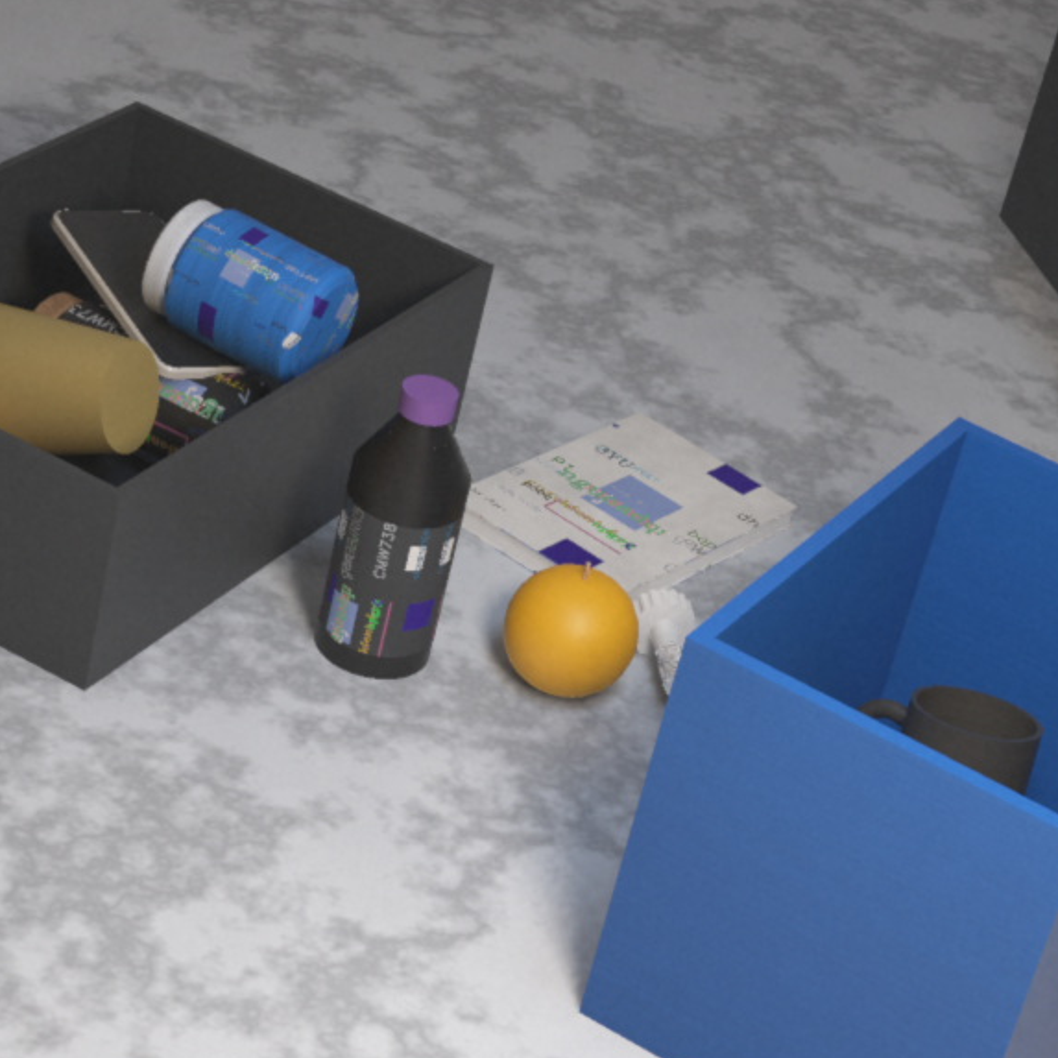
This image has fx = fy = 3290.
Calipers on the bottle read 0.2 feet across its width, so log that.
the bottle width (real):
0.2 feet
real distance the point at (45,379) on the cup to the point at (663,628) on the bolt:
1.2 feet
